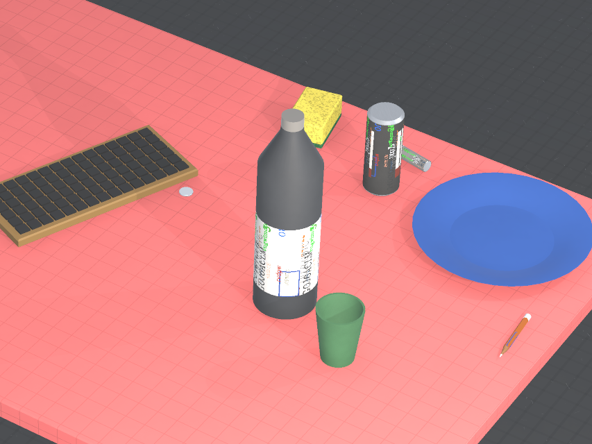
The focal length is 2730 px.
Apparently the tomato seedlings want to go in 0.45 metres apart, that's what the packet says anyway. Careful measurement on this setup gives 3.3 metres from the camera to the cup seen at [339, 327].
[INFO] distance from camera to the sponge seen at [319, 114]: 3.7 metres.
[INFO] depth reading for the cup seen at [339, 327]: 3.3 metres.
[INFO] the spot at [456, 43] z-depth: 5.18 metres.
